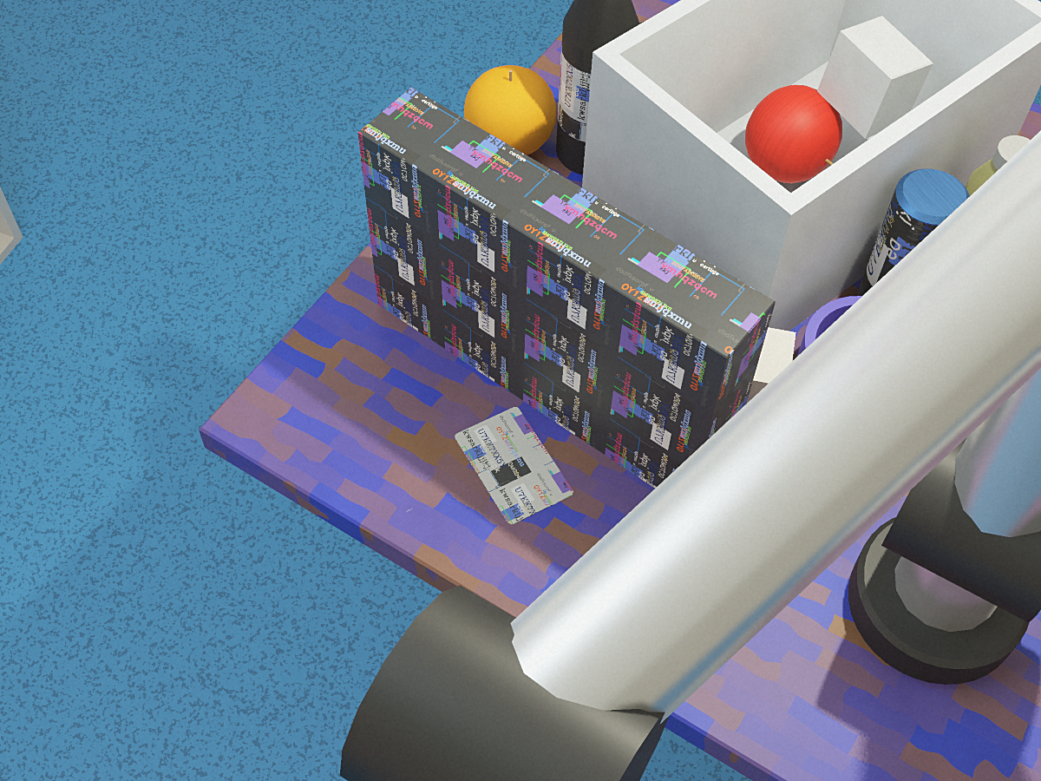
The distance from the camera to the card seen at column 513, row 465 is 99.4 cm.
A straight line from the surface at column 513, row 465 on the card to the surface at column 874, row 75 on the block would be 40.6 cm long.
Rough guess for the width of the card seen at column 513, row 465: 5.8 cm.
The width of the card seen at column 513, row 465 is 5.4 cm.
